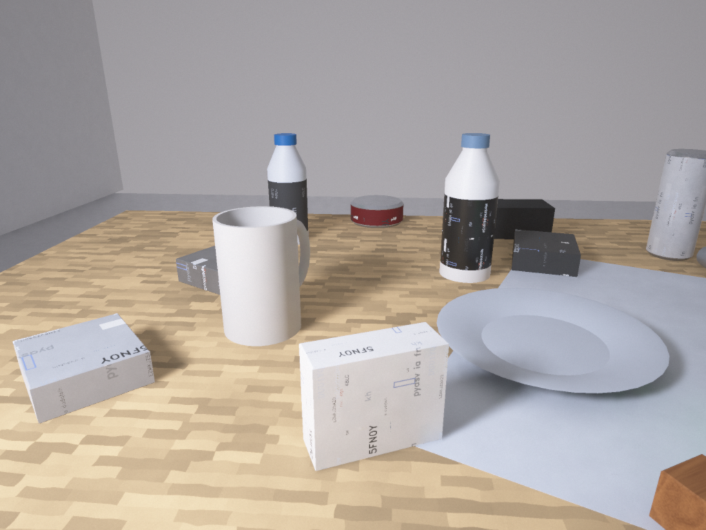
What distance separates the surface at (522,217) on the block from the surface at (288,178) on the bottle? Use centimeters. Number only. 33.3
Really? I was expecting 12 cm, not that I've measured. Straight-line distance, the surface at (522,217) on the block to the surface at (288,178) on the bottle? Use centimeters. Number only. 33.3
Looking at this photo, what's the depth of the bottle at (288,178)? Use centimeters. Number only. 66.2
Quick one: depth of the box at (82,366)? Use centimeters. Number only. 35.2
